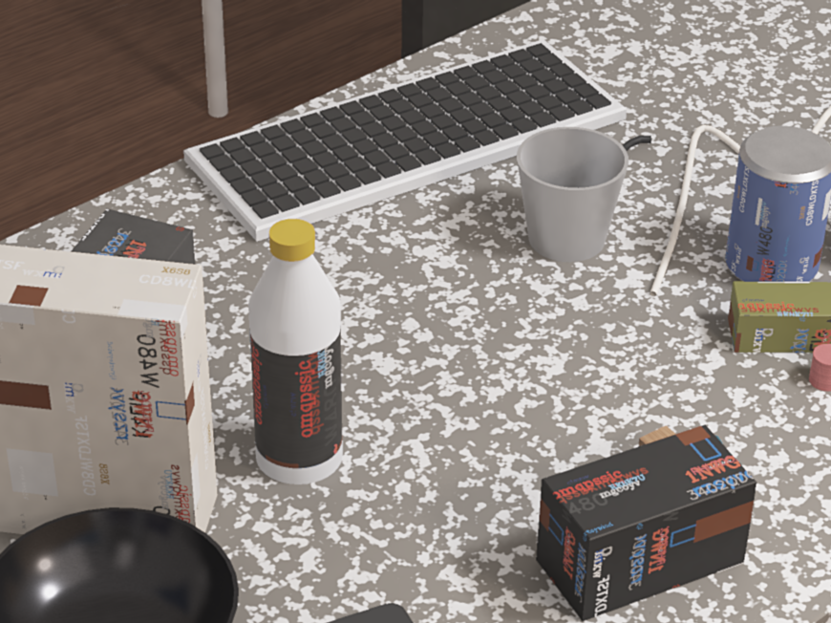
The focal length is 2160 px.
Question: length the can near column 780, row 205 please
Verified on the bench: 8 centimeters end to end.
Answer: 8 centimeters

